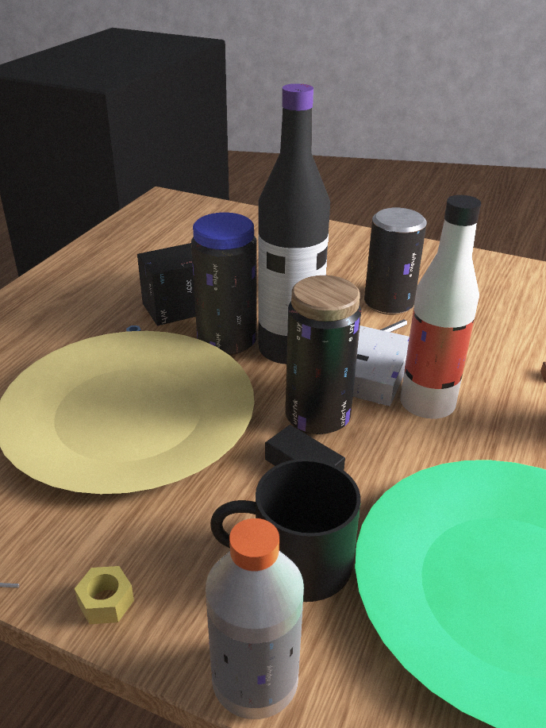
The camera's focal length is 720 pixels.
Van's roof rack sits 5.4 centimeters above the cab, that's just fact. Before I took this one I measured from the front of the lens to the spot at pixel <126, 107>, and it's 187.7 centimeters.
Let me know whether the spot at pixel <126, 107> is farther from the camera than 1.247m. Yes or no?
Yes

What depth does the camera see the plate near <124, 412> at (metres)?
0.984m

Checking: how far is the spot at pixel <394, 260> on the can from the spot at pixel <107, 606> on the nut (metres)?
0.694m

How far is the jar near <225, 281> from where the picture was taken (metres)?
1.022m

